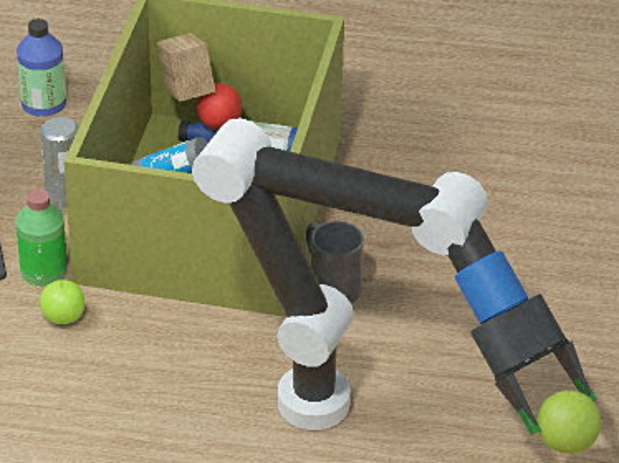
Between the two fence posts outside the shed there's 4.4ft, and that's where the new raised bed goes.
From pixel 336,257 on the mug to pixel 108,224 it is 1ft.
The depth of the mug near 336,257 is 10ft.
